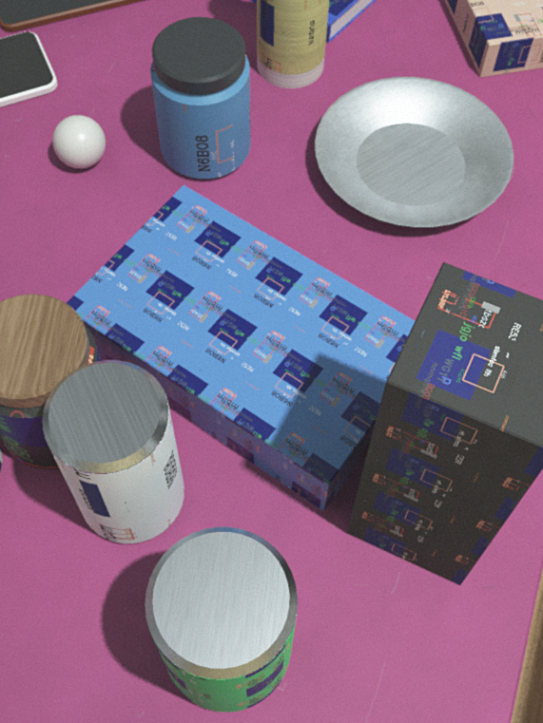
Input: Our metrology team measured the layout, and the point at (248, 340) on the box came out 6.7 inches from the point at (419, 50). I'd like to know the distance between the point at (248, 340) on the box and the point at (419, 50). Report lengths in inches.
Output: 6.7
